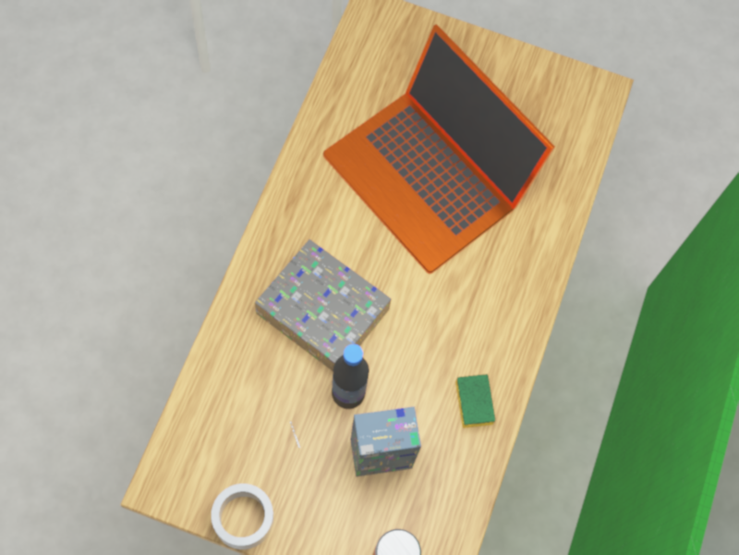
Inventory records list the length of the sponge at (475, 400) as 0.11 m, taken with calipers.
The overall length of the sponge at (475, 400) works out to 0.11 m.
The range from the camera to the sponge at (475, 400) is 2.43 m.
